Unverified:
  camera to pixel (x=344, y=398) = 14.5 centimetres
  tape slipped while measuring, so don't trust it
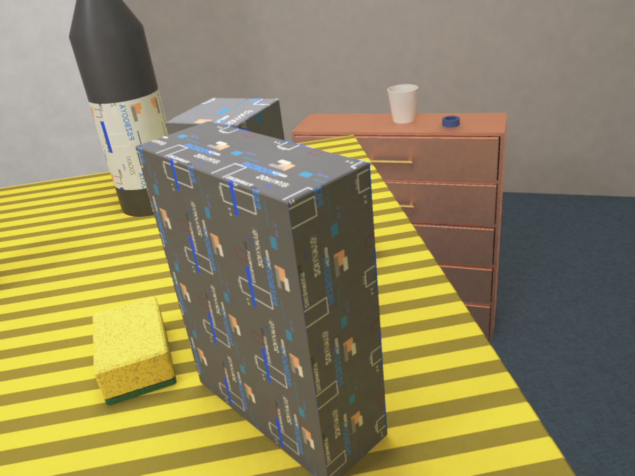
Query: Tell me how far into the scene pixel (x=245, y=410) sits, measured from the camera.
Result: ~41 centimetres.
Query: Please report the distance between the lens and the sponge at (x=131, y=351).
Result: ~44.8 centimetres.
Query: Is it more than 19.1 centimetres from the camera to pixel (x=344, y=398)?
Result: Yes.
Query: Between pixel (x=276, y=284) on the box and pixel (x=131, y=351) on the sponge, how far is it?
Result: ~20.5 centimetres.
